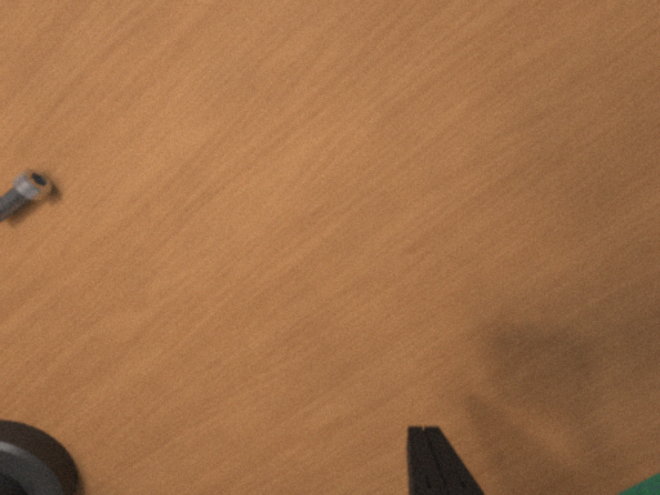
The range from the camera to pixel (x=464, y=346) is 255 millimeters.
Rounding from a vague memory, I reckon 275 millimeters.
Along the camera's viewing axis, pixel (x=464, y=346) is 255 millimeters out.
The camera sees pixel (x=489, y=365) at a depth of 260 millimeters.
